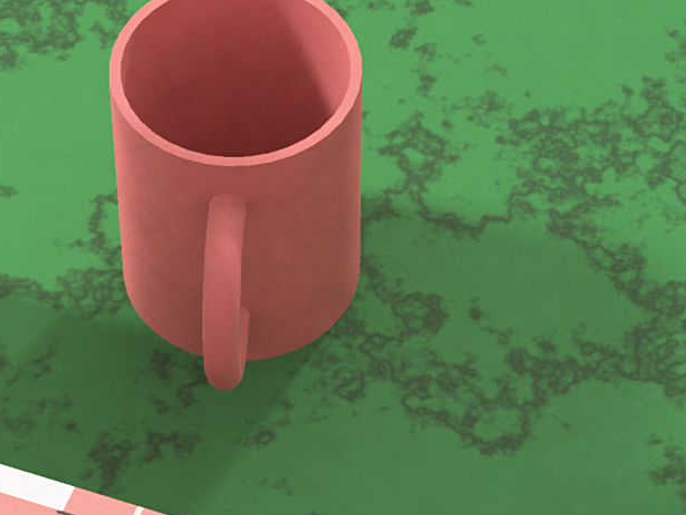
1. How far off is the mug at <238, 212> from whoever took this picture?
960 mm
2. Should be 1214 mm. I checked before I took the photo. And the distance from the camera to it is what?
1214 mm
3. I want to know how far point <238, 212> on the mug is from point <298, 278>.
60 mm
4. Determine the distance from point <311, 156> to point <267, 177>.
17 mm
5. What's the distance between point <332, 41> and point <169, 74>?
66 mm
